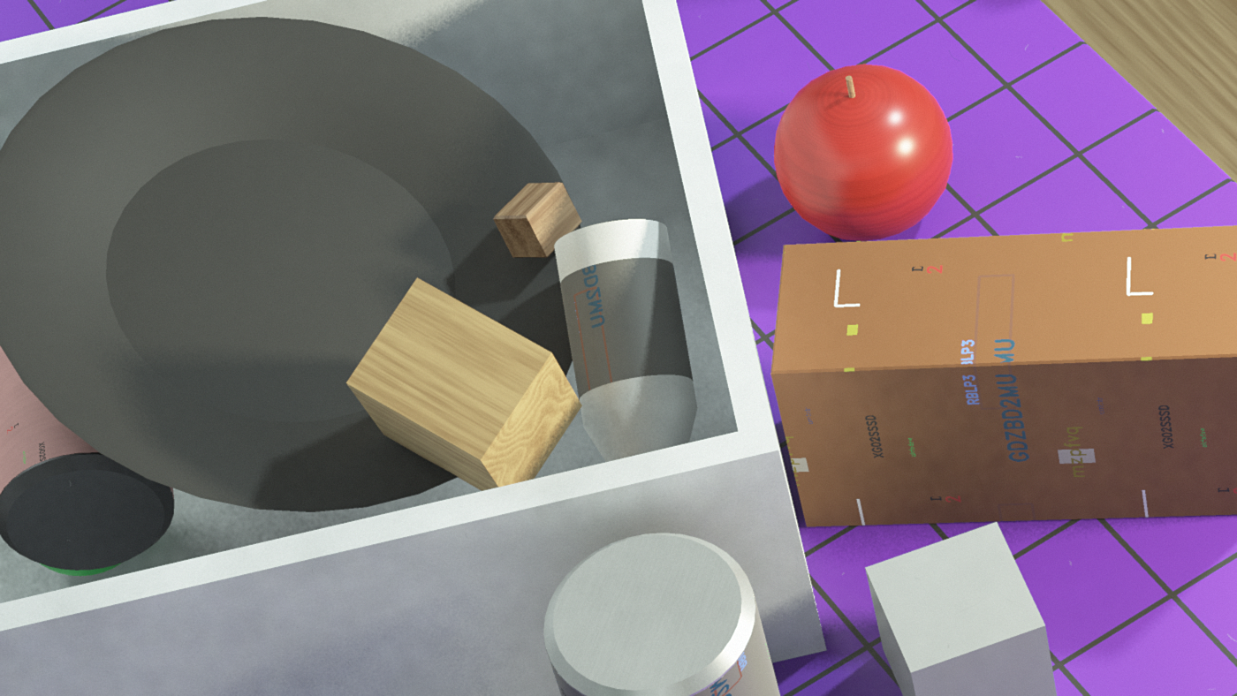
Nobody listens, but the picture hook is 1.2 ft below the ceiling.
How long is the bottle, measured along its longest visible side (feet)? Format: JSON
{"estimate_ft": 0.3}

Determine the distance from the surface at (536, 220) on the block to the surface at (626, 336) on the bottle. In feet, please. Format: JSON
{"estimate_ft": 0.2}

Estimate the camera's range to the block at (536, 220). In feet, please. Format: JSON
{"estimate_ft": 4.9}

